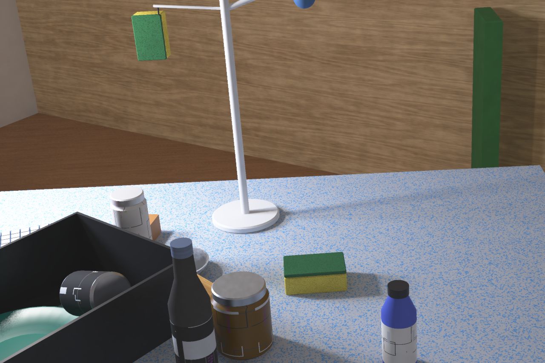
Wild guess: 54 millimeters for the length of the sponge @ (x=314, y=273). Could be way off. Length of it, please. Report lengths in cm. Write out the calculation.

Distance from the camera ≈ 141.3 cm
Endpoints: (284, 275), (346, 271)
Size in pixels = √((346 − 284)² + (275 − 271)²) = 62 px
Focal length ≈ 840 px
Actual size = distance from the camera × size in pixels ÷ focal length = 141.3 × 62 ÷ 840 = 10.4 cm
